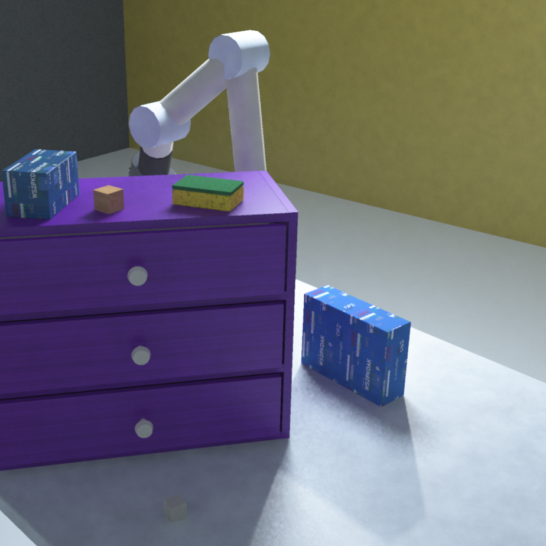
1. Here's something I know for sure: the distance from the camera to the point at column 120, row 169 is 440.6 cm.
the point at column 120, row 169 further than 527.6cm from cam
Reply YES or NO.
NO.
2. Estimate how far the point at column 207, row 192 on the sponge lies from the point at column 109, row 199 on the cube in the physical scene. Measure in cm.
11cm.
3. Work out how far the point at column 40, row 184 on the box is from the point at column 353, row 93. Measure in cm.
309.2cm.
